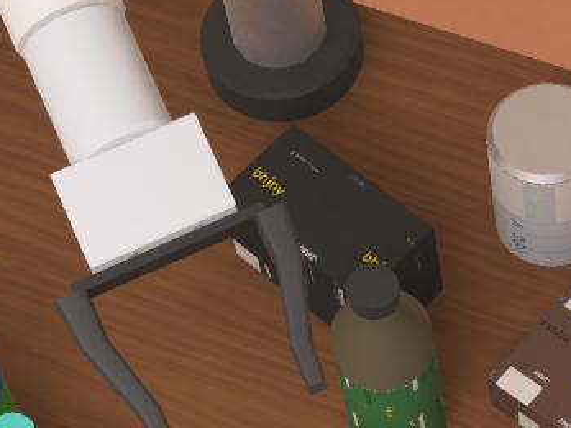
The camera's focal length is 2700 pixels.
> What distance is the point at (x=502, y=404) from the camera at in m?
1.7 meters
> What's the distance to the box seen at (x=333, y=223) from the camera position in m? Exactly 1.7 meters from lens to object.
1.7 meters
